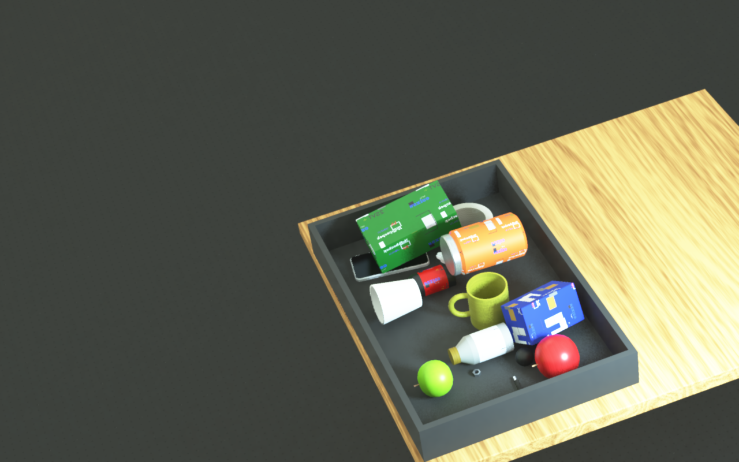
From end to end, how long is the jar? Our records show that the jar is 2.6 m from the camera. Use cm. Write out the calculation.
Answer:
Distance from the camera ≈ 260.0 cm, as given
Edges: (443, 257), (524, 231)
Size in the image = √((524 - 443)² + (257 - 231)²) = 85 px
Focal length ≈ 1710 px
True size = distance from the camera × size in the image / focal length = 260.0 × 85 / 1710 = 12.9 cm
